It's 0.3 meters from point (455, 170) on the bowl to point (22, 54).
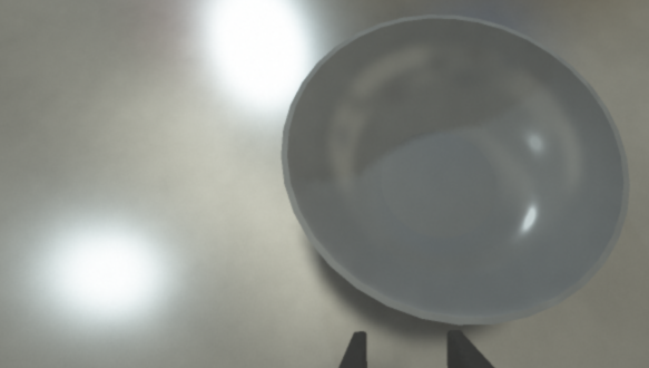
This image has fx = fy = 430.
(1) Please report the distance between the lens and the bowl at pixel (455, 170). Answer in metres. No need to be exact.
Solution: ~0.26 meters
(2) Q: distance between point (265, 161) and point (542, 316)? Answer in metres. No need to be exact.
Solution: ~0.18 meters
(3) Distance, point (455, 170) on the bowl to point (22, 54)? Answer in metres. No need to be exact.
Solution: 0.3 meters
